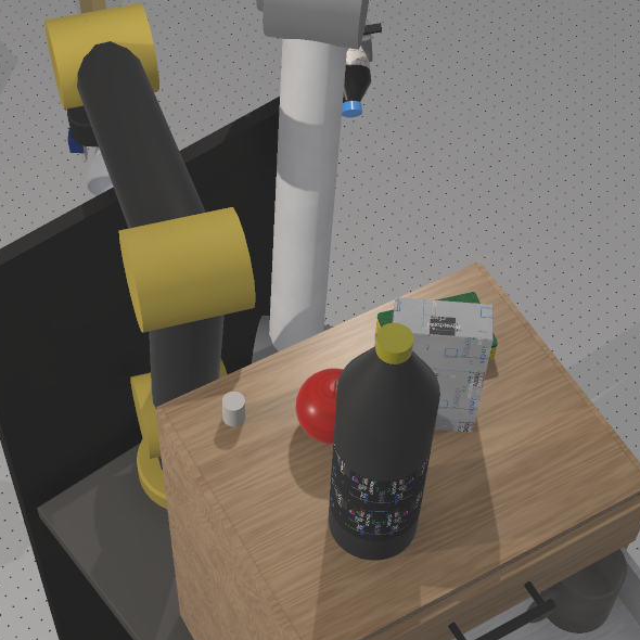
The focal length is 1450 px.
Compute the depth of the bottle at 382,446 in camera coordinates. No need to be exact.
~122 centimeters

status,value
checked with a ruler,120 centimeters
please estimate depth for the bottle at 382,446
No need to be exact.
120 centimeters

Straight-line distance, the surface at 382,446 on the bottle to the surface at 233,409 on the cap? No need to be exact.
~27 centimeters

